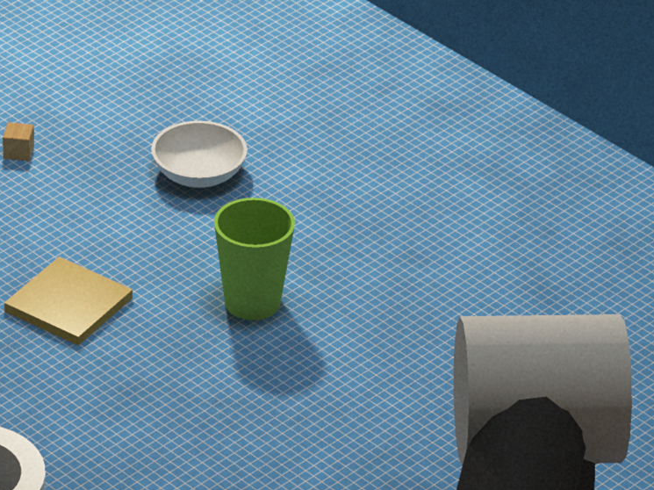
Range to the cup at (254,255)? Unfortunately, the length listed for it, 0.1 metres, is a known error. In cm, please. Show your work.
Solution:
Real size ≈ 9.9 cm
Endpoints: (254, 198), (254, 320)
Size in pixels = 320 − 198 = 122 px
Focal length ≈ 3600 px
Depth = focal length × real size / size in pixels = 3600 × 9.9 / 122 = 292.1 cm
